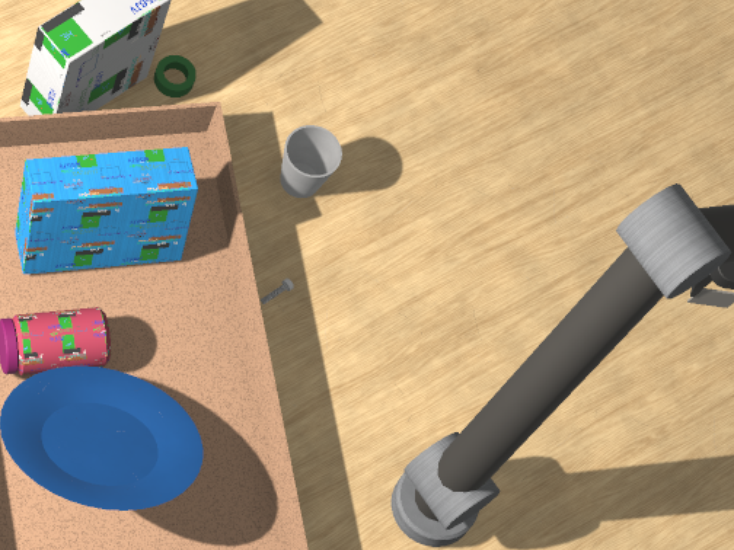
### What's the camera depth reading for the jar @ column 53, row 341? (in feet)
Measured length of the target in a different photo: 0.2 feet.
Around 10 feet

